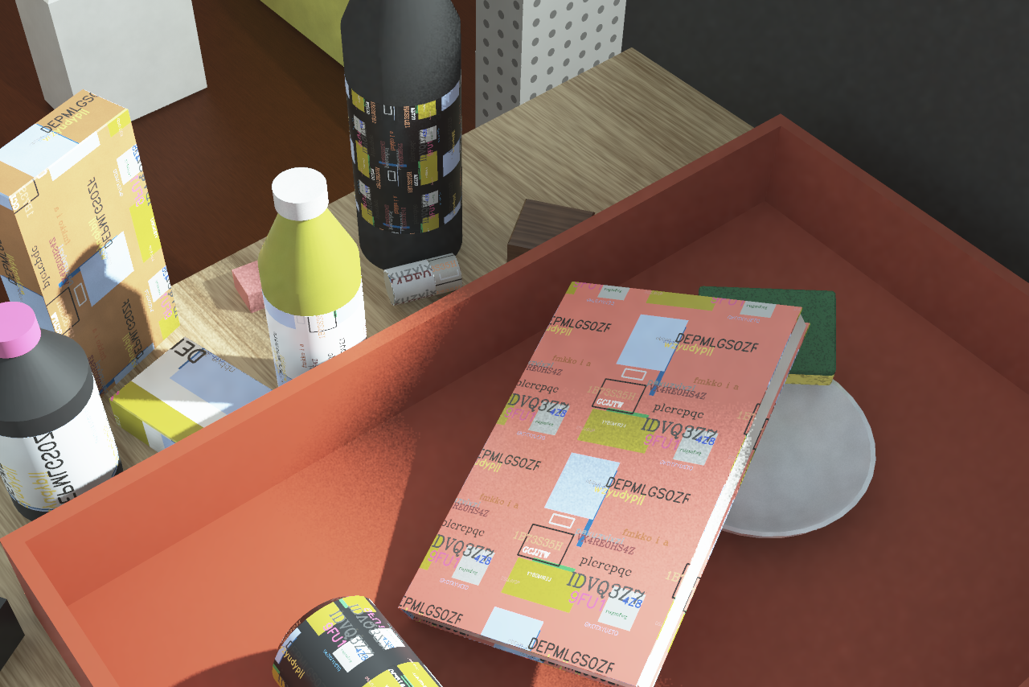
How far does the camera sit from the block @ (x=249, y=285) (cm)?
90.9
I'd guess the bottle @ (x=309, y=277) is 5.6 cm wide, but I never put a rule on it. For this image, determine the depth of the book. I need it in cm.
72.9
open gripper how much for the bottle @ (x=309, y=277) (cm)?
5.7
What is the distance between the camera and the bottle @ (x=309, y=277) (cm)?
74.6
